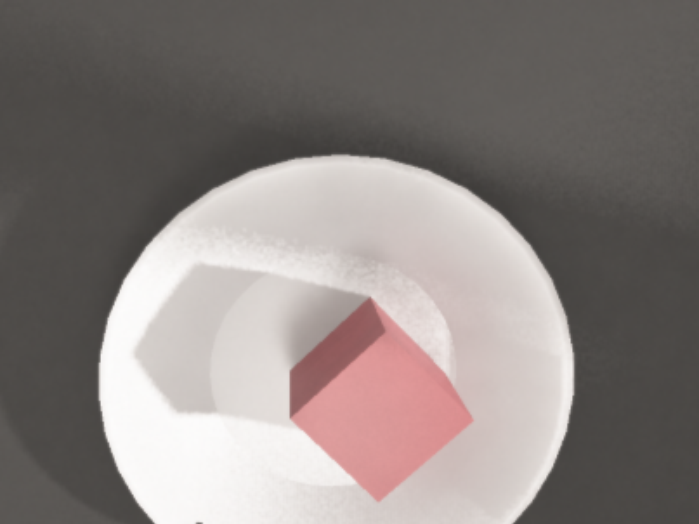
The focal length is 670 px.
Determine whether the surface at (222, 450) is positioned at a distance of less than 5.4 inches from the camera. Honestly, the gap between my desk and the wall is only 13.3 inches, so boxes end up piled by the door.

Nope

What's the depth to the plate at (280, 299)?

Approximately 8.7 inches

